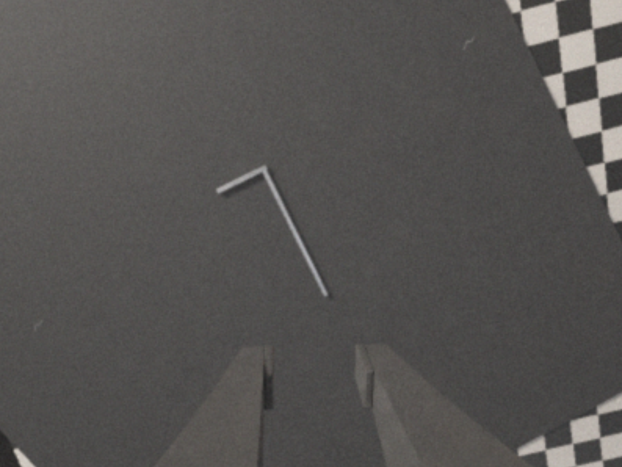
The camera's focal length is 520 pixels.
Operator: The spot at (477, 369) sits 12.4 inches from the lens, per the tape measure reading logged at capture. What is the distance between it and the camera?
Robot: 12.4 inches
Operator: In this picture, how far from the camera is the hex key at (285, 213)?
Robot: 11.1 inches
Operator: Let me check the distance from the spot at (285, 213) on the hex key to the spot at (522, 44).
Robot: 5.9 inches
